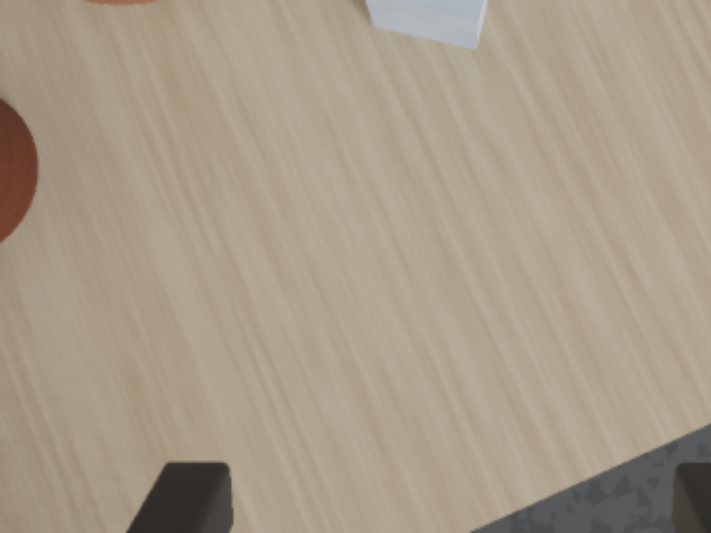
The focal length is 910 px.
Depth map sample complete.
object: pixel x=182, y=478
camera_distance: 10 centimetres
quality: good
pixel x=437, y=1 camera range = 19 centimetres
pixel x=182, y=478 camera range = 10 centimetres
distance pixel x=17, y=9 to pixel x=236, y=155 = 7 centimetres
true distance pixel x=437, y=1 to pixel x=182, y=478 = 12 centimetres
